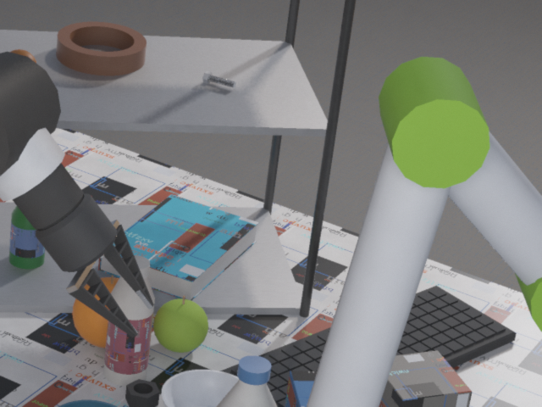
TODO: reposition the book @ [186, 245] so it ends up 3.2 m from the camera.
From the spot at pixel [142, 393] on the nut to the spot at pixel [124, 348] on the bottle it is 0.05 m.
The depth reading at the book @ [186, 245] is 2.17 m.
